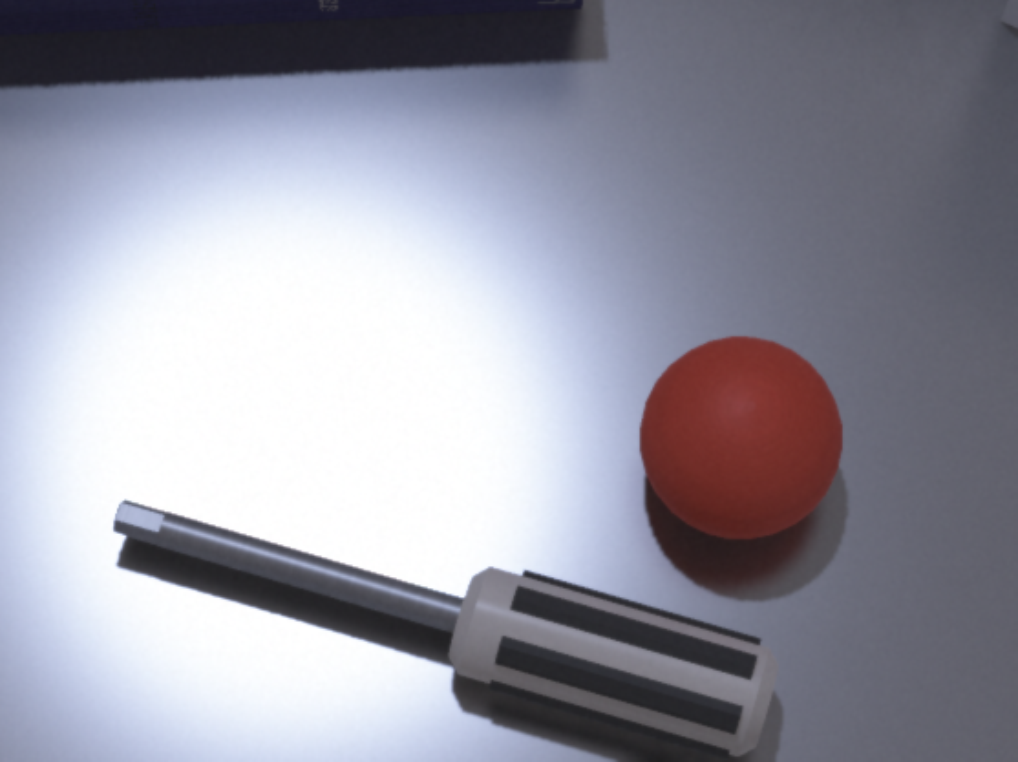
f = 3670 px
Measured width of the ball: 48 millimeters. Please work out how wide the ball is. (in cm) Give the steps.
True size = 4.8 cm (from the question)
So the width is 4.8 cm.
